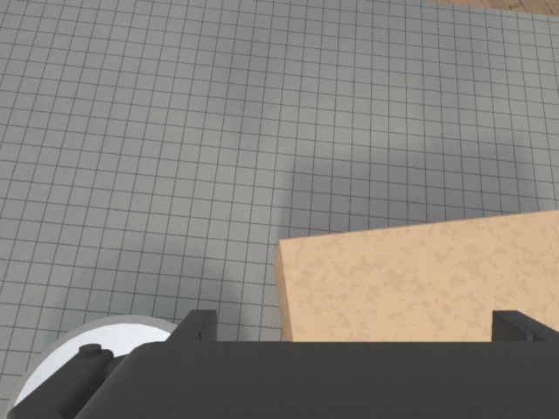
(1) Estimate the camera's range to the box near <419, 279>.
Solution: 19.3 cm
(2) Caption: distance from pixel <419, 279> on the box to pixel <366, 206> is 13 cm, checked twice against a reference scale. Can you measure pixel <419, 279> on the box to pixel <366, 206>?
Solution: 13 cm
